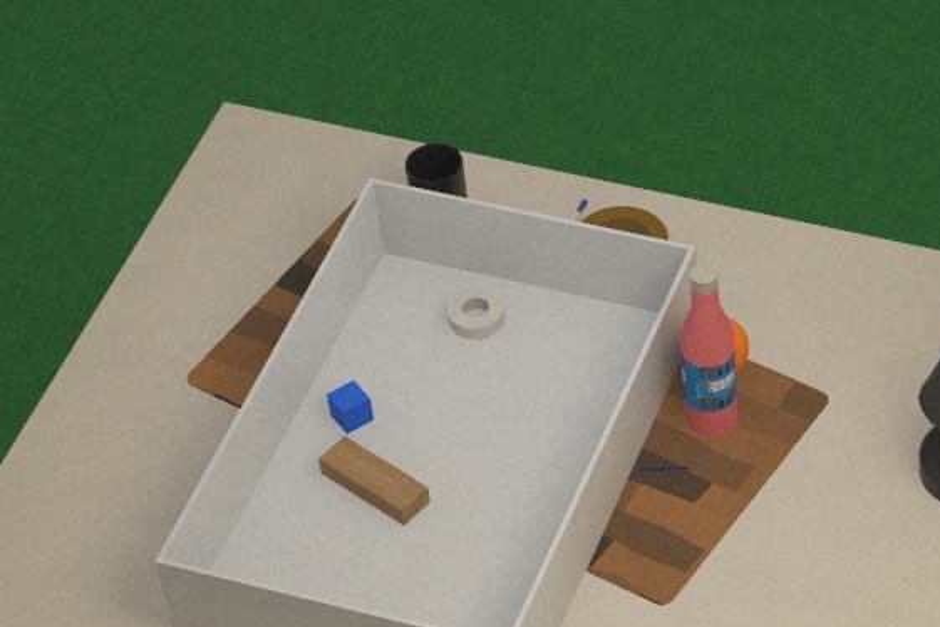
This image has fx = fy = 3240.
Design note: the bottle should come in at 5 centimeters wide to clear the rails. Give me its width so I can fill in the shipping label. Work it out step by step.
Depth ≈ 355.4 cm
Opposite edges: (680, 350), (734, 348)
Apparent size = sqrt((734 - 680)^2 + (350 - 348)^2) = 54 px
Actual size = depth * apparent size / focal length = 355.4 * 54 / 3240 = 5.9 cm
